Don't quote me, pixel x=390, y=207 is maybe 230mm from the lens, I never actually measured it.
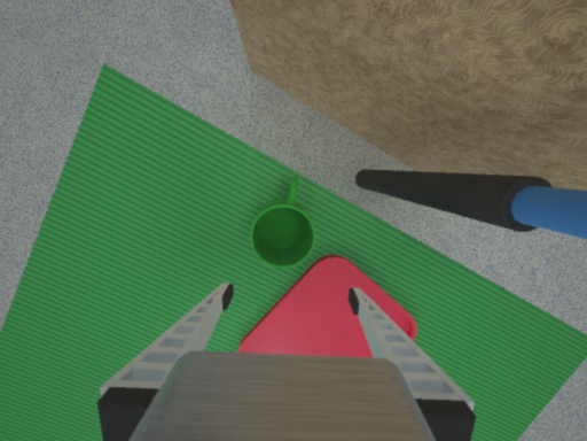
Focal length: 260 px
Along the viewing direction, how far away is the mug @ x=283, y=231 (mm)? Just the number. 420
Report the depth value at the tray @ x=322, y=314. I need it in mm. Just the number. 455
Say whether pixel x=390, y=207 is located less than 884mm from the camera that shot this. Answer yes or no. no
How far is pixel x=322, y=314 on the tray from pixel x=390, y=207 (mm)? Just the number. 931
